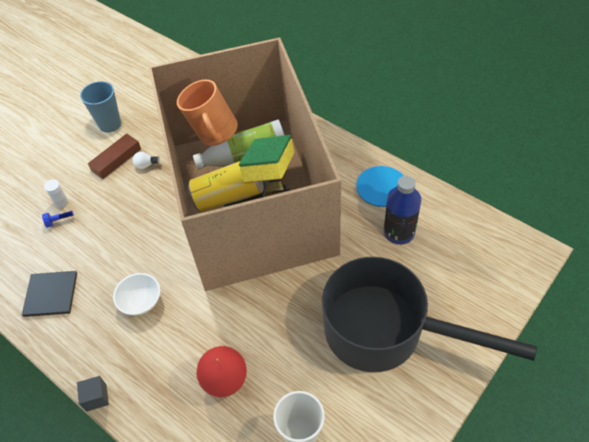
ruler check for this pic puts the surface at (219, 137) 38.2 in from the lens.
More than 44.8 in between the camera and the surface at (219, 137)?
No.
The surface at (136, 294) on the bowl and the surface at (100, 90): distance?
16.6 in.
